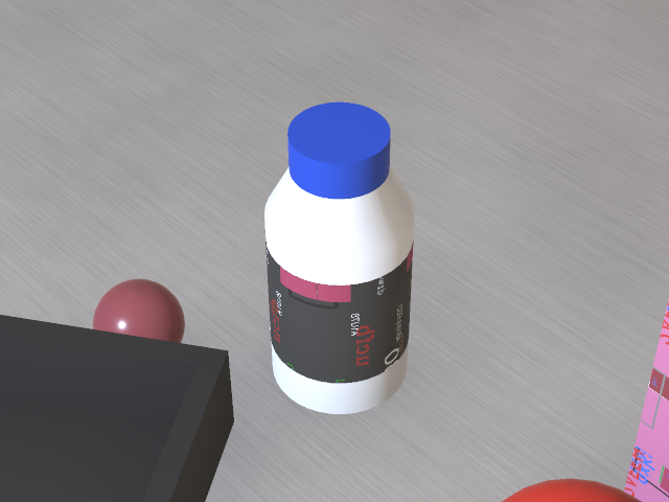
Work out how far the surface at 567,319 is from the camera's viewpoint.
45.7 cm

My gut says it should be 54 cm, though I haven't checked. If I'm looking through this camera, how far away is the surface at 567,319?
45.7 cm

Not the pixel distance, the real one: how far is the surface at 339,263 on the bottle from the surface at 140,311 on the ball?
7.7 cm

